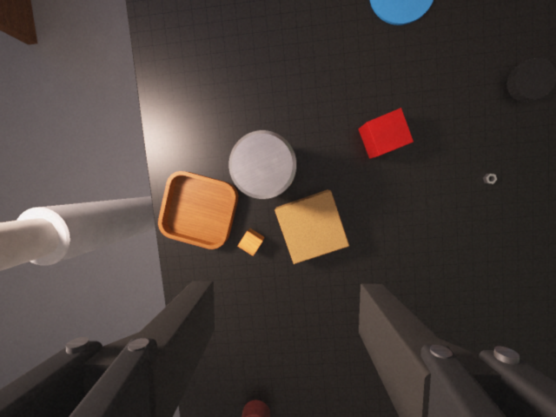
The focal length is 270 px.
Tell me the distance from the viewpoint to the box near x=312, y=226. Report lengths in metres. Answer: 0.365 m
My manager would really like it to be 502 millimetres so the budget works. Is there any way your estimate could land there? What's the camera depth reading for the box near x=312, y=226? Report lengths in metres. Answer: 0.365 m
